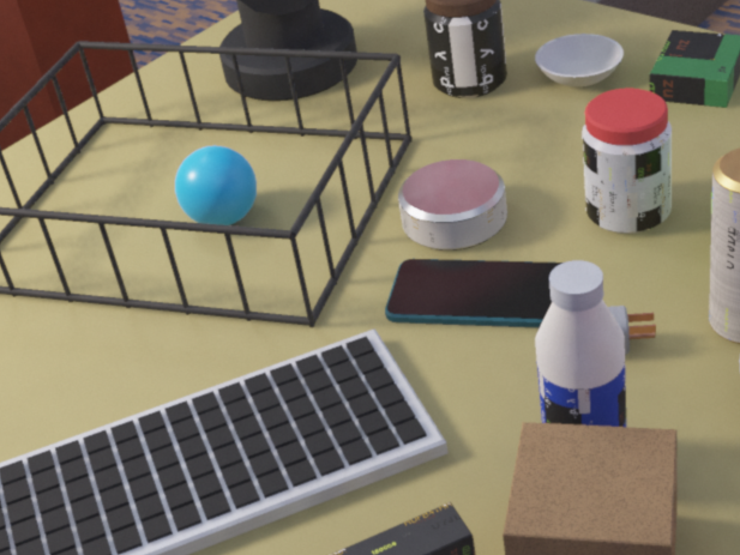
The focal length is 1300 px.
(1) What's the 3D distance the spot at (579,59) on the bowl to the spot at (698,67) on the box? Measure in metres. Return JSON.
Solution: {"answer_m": 0.127}
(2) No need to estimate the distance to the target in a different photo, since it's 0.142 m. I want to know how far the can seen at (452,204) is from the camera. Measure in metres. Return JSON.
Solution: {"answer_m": 1.007}
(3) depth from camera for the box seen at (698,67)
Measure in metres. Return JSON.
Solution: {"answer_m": 1.131}
